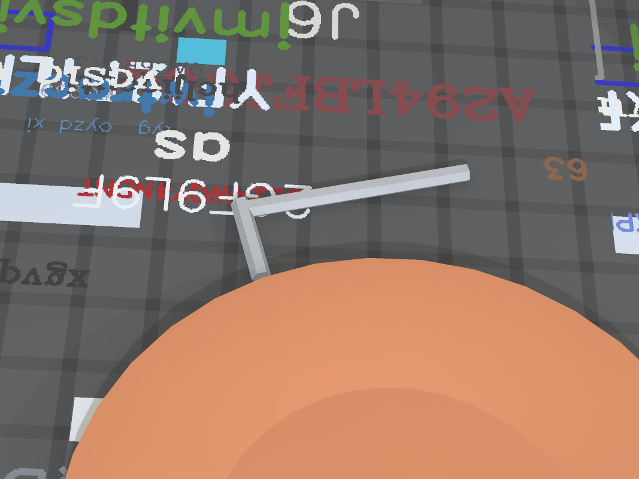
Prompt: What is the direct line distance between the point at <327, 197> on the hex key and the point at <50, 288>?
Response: about 10 centimeters

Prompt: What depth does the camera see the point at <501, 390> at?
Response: about 50 centimeters

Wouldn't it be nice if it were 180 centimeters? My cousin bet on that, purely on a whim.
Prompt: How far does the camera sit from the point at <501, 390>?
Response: about 50 centimeters

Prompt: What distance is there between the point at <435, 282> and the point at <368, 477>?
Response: about 7 centimeters

